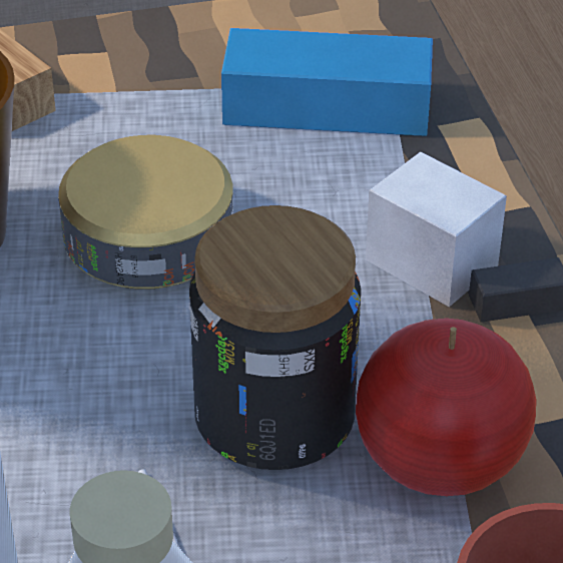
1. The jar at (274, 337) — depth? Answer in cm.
66
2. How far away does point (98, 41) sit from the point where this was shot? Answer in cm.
96
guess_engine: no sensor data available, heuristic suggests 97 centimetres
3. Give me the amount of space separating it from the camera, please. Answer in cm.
96
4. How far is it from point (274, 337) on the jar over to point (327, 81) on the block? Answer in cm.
25
